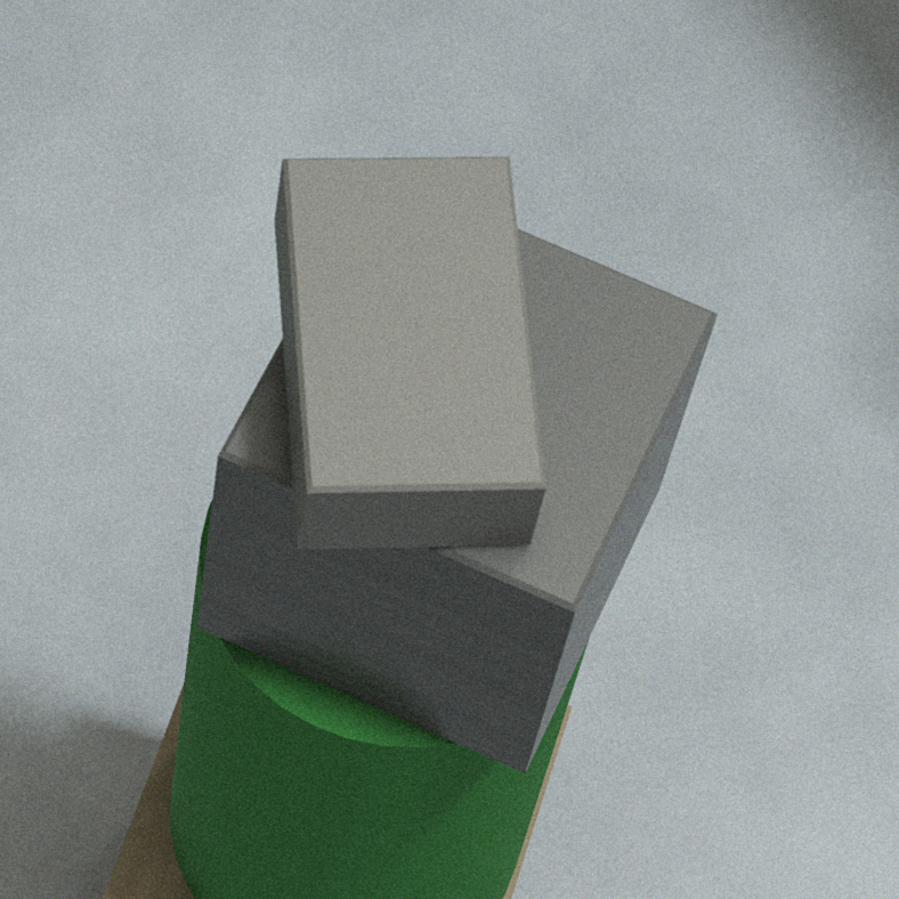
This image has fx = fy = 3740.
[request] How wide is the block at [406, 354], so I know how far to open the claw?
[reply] About 2.5 cm across.
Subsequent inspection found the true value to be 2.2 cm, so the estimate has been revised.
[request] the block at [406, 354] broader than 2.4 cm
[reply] No.
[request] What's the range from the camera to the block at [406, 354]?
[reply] 33.2 cm.
